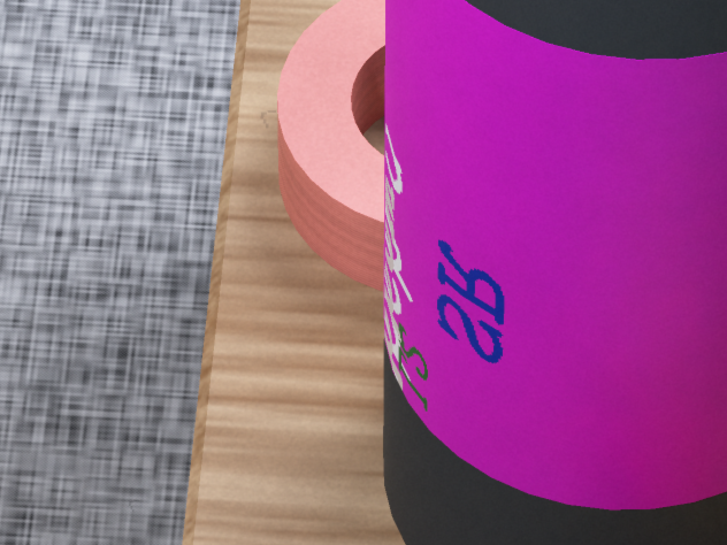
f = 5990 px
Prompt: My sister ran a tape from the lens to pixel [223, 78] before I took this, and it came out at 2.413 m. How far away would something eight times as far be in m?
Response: 19.304 m

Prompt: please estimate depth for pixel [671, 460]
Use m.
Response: approximately 1.181 m

